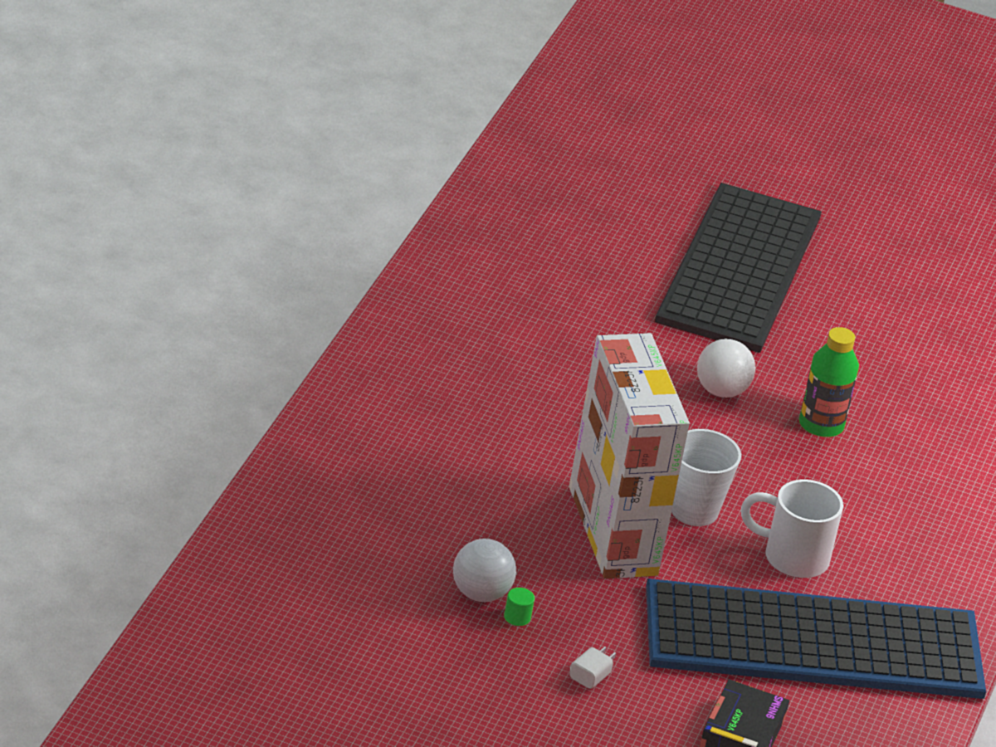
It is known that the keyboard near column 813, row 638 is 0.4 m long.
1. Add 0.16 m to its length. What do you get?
0.56 m
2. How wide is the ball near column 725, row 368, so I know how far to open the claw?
roughly 0.07 m
